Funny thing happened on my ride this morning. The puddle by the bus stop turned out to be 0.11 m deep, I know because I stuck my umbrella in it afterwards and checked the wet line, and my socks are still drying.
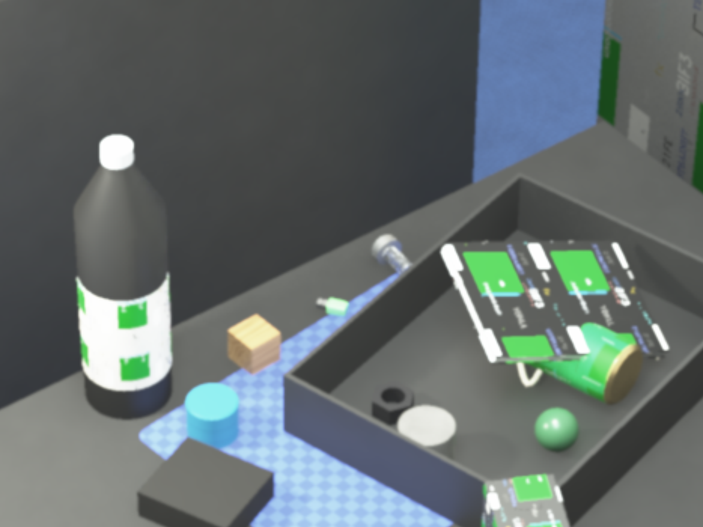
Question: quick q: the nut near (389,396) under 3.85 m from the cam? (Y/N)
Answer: Y

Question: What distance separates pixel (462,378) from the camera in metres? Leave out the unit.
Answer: 3.12

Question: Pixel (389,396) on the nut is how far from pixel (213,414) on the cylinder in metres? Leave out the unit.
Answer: 0.19

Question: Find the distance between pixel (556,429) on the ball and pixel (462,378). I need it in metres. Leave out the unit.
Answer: 0.15

